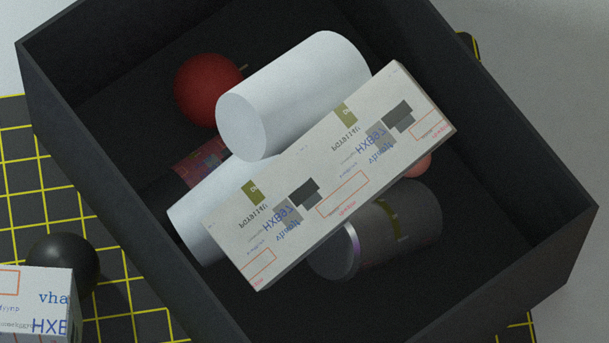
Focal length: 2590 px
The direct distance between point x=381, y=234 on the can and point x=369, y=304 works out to 0.1 m.
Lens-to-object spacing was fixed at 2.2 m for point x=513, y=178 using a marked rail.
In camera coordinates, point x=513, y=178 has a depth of 2.2 m.
